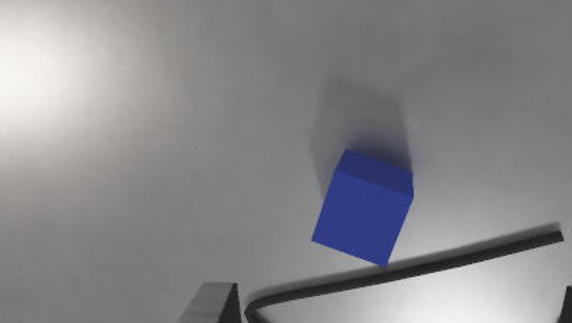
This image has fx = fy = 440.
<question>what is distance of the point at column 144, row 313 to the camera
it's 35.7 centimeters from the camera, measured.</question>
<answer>35.7 centimeters</answer>
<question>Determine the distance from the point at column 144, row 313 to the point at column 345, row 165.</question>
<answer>21 centimeters</answer>
